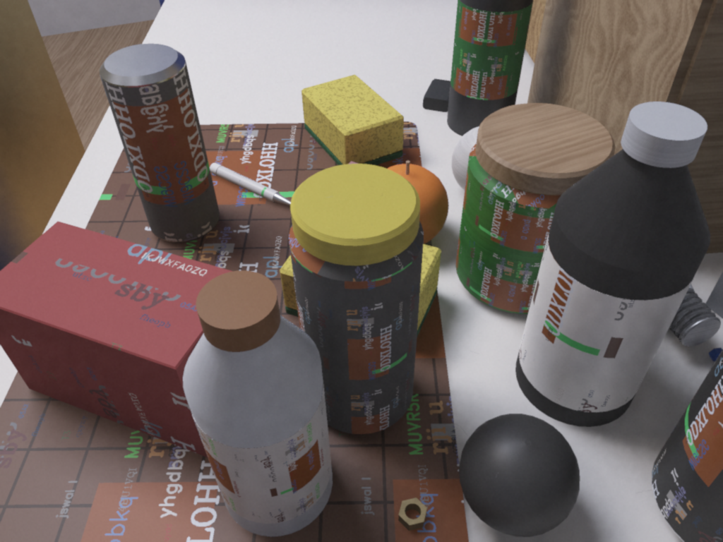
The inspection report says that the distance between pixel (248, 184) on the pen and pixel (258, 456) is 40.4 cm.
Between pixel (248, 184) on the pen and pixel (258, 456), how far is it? 40.4 cm
